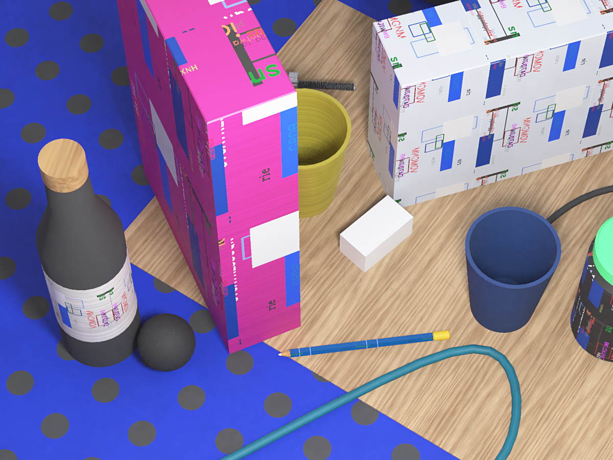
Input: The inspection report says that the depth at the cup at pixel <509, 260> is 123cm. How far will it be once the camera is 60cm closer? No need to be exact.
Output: 63cm
